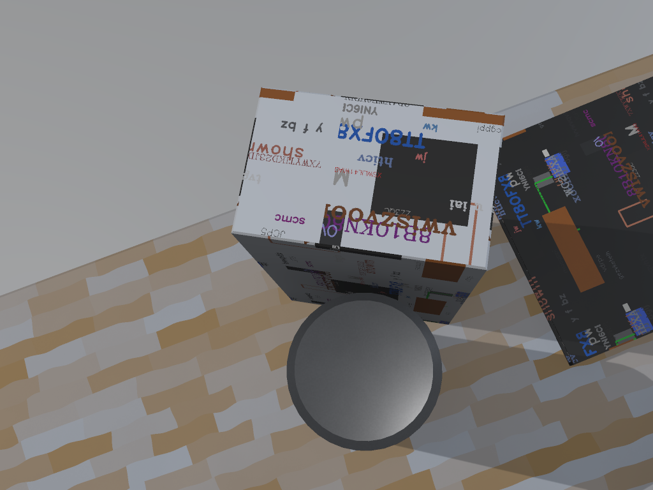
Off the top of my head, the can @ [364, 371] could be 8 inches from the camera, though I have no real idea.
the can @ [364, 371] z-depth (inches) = 11
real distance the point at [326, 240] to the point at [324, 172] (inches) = 1.1
